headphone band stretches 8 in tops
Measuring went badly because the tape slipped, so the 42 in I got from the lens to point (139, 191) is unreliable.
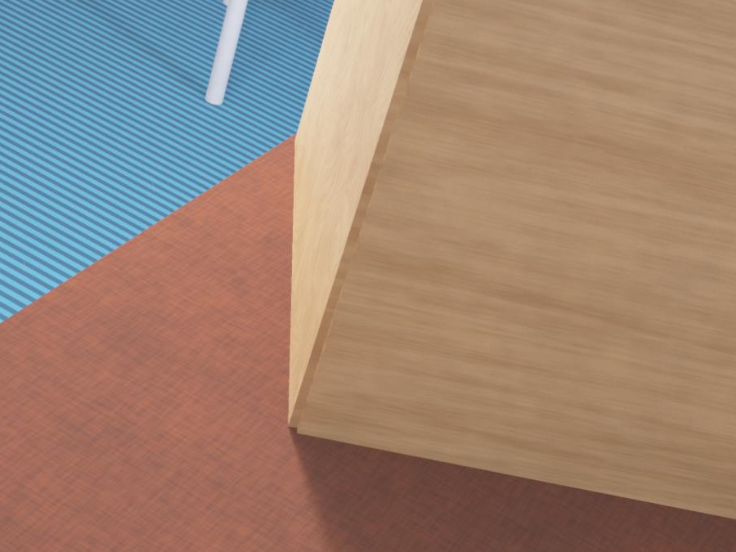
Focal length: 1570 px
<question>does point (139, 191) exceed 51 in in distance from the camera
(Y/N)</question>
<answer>Y</answer>
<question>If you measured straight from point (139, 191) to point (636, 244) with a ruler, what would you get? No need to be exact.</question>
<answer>64 in</answer>
